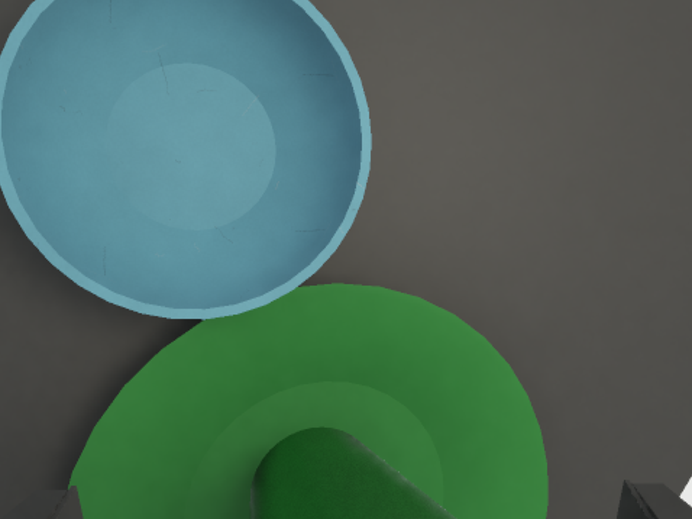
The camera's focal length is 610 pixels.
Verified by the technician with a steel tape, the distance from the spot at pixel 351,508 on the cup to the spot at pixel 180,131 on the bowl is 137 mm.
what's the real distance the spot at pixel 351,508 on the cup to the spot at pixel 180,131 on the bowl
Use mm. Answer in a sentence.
I'll go with the given 137 mm.
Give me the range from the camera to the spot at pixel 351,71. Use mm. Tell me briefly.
Depth: 194 mm.
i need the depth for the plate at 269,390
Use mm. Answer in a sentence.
The camera is 231 mm from the plate at 269,390.
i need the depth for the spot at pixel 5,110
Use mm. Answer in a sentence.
The depth is 171 mm.
